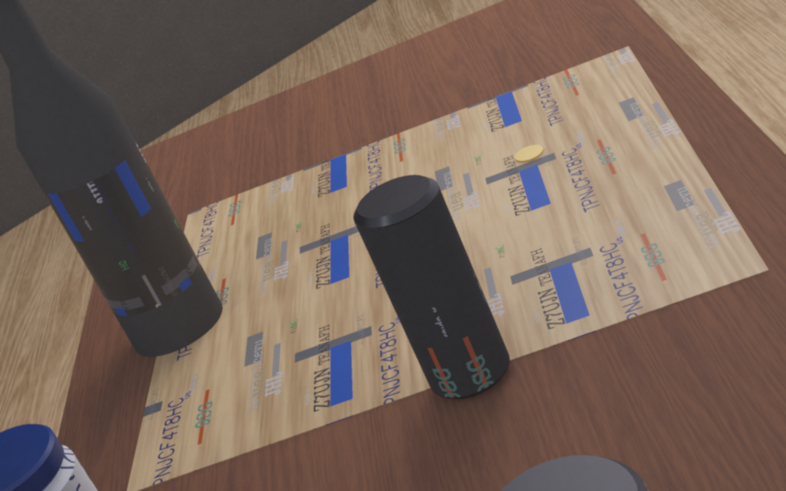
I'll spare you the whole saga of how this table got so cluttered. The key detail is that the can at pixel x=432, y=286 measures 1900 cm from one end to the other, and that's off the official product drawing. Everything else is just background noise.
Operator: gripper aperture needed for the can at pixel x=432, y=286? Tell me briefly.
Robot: I'd put it at 5.2 cm.
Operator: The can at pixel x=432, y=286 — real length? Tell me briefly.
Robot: Roughly 14 cm. The 1900 cm figure must have the wrong number or unit.
